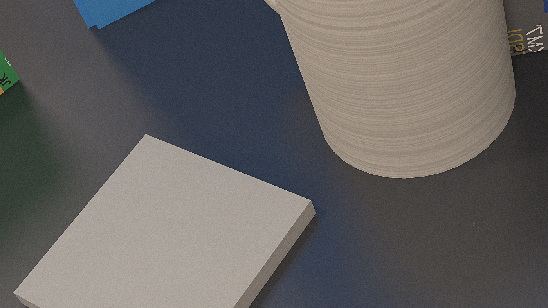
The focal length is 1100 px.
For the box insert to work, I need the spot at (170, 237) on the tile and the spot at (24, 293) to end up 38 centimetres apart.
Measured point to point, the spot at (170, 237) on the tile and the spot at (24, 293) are 5.2 centimetres apart.
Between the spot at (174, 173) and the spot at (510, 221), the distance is 11.6 centimetres.
